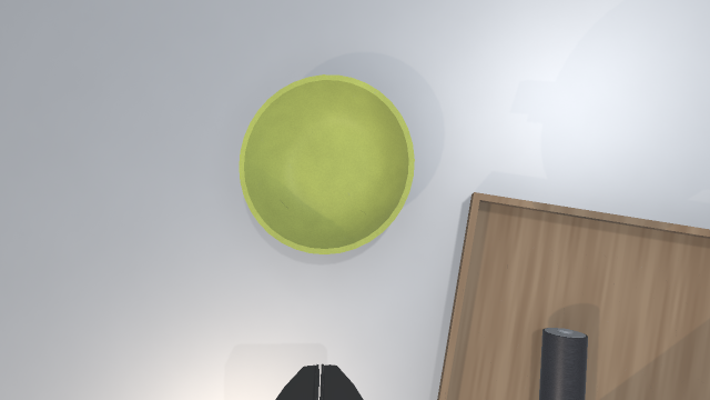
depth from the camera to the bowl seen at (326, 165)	27 centimetres
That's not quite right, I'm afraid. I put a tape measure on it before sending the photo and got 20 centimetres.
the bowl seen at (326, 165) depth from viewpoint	20 centimetres
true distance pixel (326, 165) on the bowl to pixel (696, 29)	16 centimetres
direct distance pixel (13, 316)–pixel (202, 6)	18 centimetres
